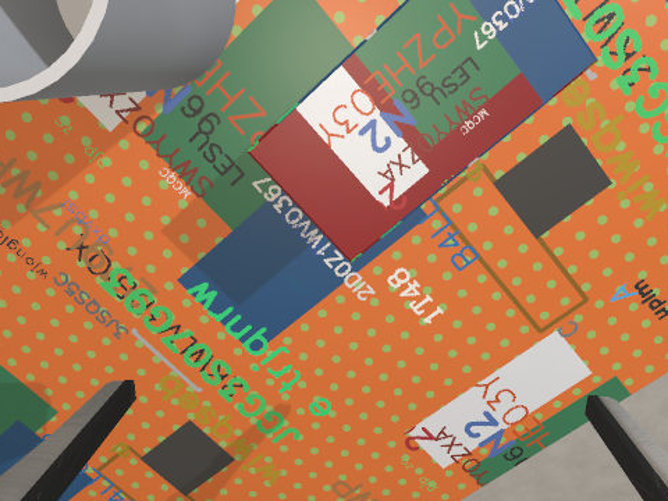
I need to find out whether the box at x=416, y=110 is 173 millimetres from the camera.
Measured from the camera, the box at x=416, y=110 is 136 millimetres away.
